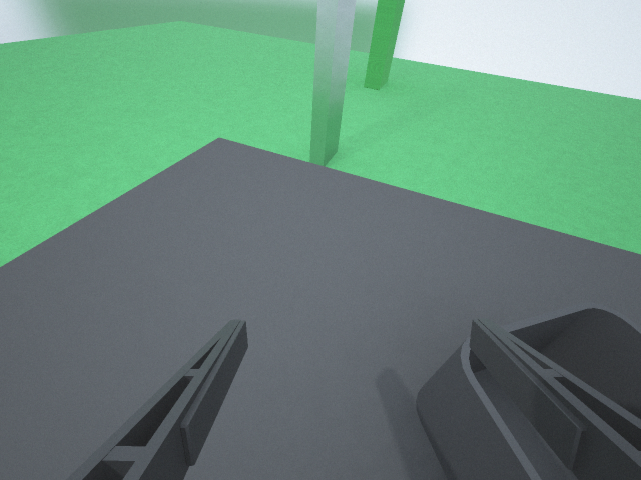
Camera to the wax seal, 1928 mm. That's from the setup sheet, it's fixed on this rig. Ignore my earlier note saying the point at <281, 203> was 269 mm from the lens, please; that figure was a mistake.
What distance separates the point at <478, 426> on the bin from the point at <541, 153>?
2440 mm.

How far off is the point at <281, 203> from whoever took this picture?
309 mm.

